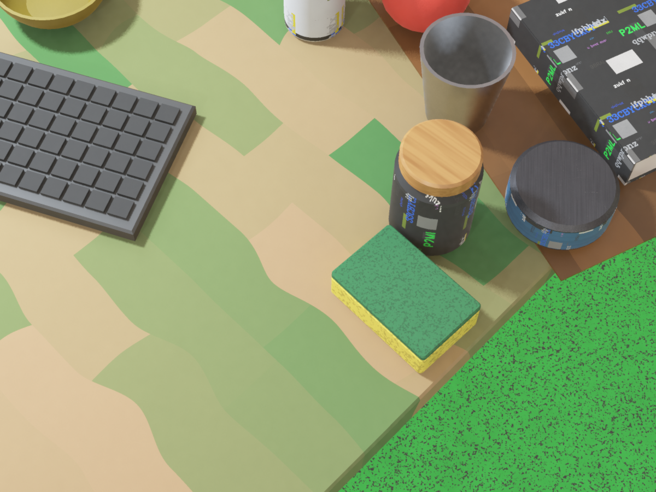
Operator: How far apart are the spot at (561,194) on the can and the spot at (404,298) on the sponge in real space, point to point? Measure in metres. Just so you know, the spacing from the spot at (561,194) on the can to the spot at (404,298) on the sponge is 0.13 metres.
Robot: Straight-line distance, the spot at (561,194) on the can to the spot at (404,298) on the sponge: 0.13 metres.
